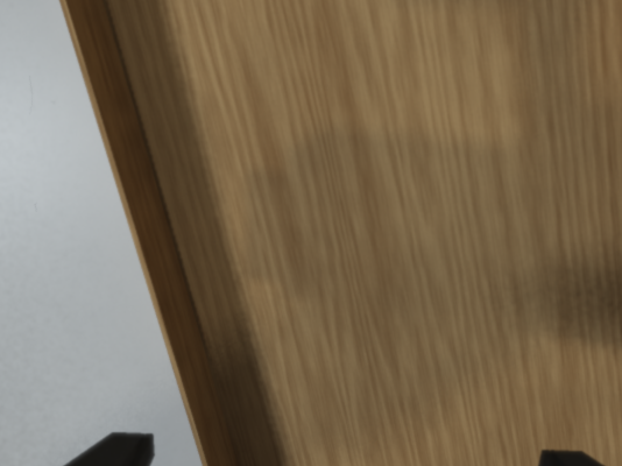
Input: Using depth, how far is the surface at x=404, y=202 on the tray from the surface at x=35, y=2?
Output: The 3D distance between the surface at x=404, y=202 on the tray and the surface at x=35, y=2 comes to 151 mm.
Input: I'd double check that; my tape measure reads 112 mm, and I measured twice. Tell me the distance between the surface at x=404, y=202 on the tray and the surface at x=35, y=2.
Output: Measured in 3D, the distance from the surface at x=404, y=202 on the tray to the surface at x=35, y=2 is 112 mm.
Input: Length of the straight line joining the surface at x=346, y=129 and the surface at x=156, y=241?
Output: A string stretched from the surface at x=346, y=129 to the surface at x=156, y=241 would measure 59 mm.
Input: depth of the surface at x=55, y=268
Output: The range from the camera to the surface at x=55, y=268 is 155 mm.
